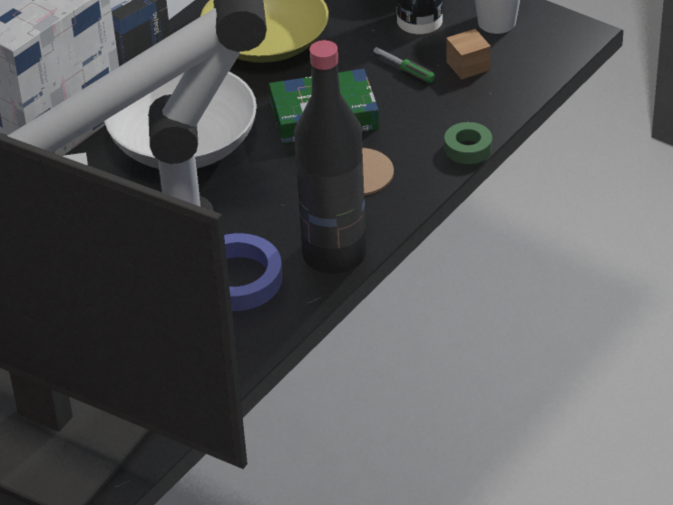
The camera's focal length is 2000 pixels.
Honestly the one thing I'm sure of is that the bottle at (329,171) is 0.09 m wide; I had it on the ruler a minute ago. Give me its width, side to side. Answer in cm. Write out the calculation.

Actual span = 9.0 cm (given)
Answer: 9.0 cm
